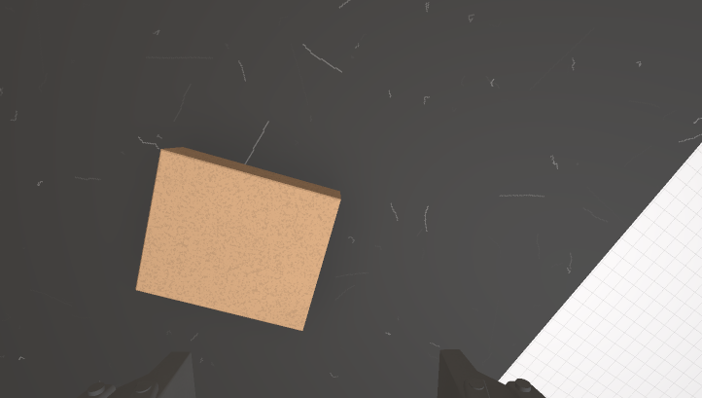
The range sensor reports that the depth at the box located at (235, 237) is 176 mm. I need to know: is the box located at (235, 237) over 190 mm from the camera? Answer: no
